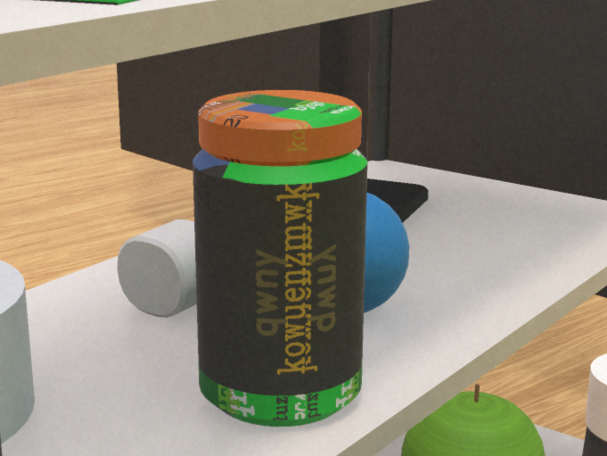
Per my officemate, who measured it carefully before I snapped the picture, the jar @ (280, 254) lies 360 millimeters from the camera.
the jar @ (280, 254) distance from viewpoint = 360 millimeters
